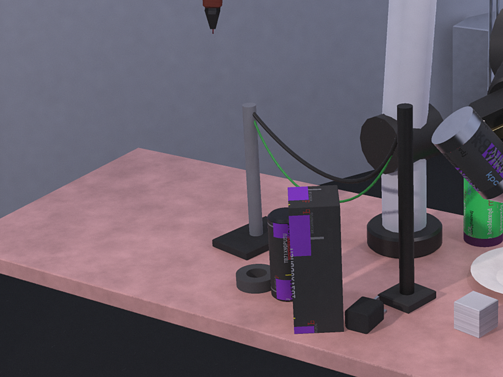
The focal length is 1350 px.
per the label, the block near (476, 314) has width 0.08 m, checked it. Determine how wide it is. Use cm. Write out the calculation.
True span = 8.0 cm (as stated)
There's nothing to calculate: the width is 8.0 cm.
